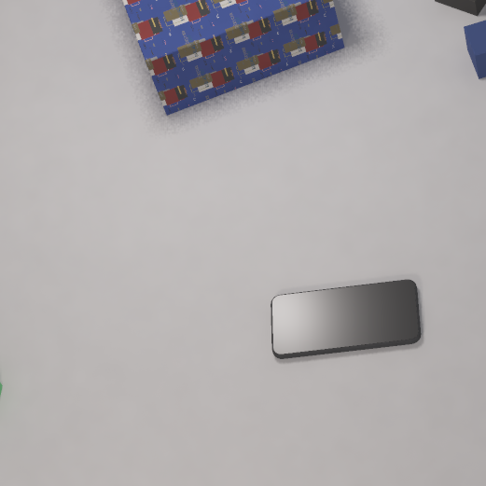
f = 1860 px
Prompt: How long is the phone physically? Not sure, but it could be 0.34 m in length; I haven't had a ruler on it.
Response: about 0.15 m

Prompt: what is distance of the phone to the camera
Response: about 1.87 m

